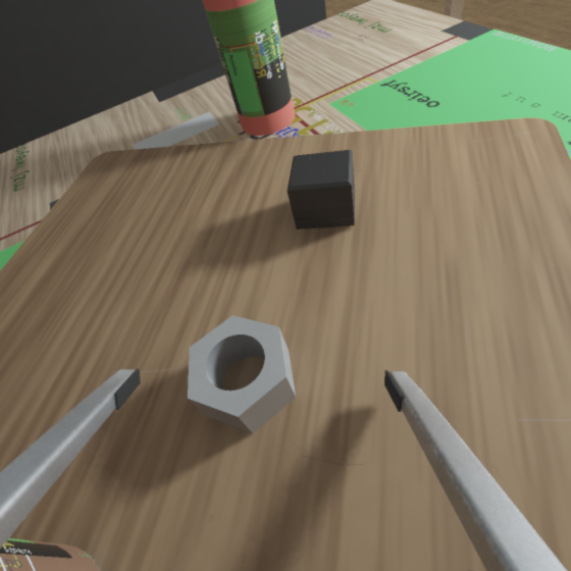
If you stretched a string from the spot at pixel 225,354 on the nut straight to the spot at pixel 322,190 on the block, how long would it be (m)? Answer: It comes to 0.095 m.
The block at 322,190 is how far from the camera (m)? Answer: The depth is 0.189 m.
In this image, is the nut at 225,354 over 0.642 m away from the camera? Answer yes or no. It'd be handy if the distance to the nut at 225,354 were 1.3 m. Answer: no
